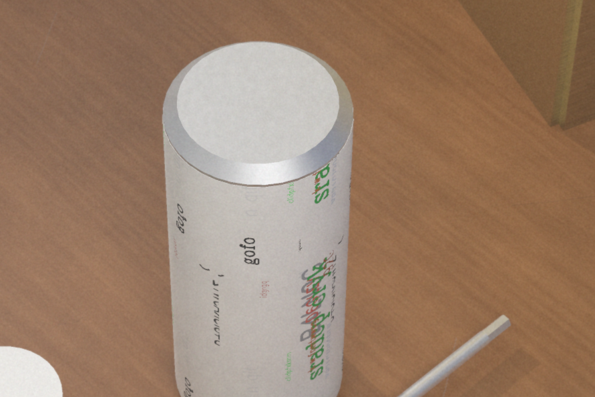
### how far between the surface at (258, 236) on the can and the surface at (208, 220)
1.4 cm

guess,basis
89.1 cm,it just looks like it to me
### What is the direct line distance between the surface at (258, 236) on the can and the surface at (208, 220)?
1.4 cm

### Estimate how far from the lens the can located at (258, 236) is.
67.6 cm

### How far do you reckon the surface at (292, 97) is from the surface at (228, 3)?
21.3 cm

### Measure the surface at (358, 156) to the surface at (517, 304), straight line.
8.1 cm

